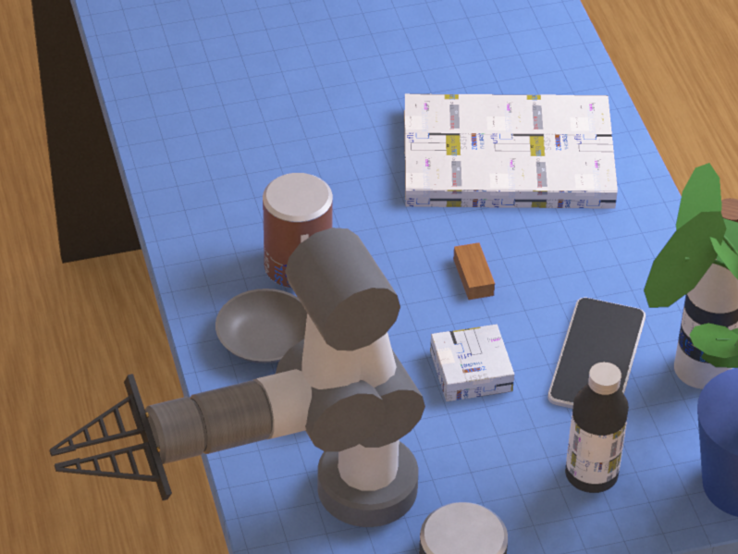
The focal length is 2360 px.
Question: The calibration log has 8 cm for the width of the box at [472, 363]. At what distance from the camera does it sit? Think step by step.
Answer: True span ≈ 8.0 cm, as given
Edges: (435, 368), (508, 357)
Span in the image = sqrt((508 - 435)^2 + (368 - 357)^2) = 74 px
Distance from the camera = focal length * true span / span in the image = 2360 * 8.0 / 74 = 255.1 cm
